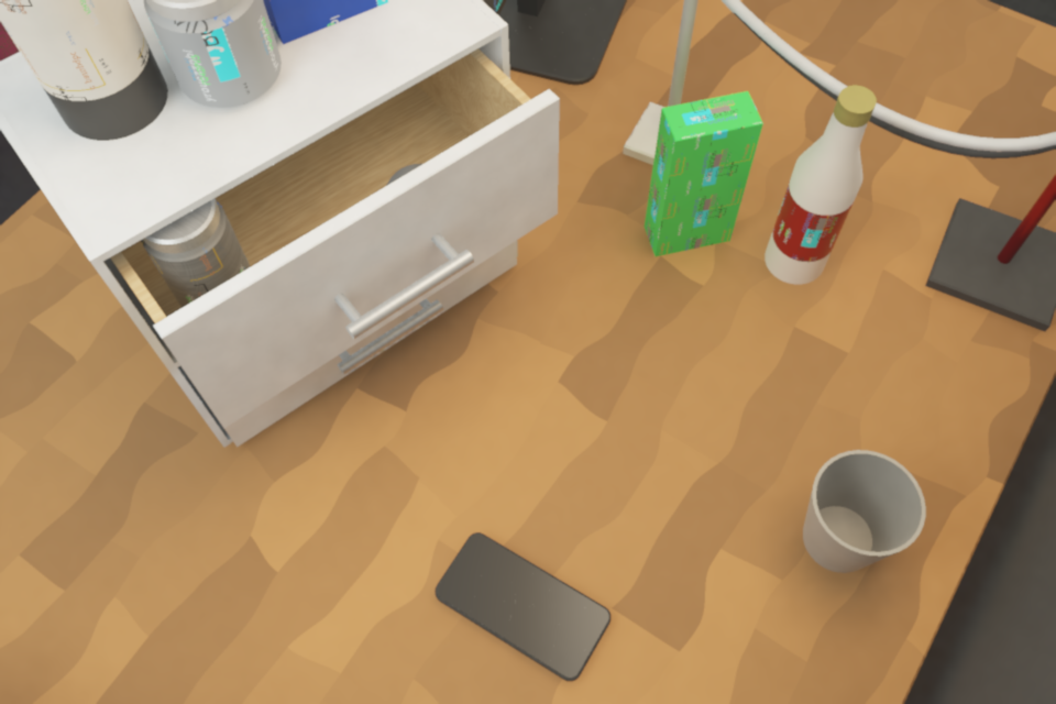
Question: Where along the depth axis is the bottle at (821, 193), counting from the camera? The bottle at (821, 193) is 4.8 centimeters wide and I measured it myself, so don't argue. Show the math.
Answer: Actual size = 4.8 cm, as given
Edge pixels: (793, 171), (855, 197)
Size in pixels = √((855 − 793)² + (197 − 171)²) = 67 px
Focal length ≈ 990 px
Depth = focal length × actual size / size in pixels = 990 × 4.8 / 67 = 70.9 cm
